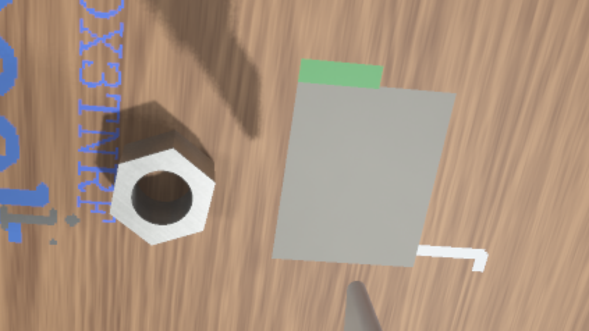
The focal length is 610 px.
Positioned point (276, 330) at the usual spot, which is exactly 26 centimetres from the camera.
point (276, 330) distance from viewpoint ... 26 centimetres
